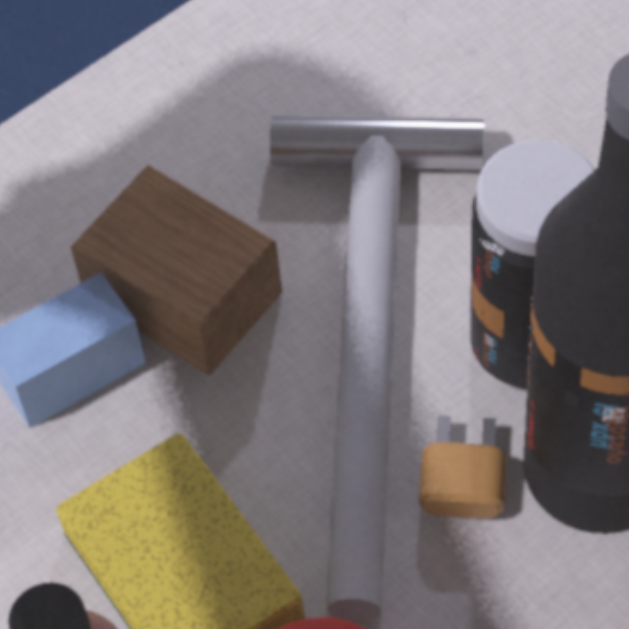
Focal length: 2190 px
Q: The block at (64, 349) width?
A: 6.9 centimetres.
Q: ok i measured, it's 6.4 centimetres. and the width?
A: 6.4 centimetres.
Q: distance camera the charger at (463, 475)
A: 95.6 centimetres.
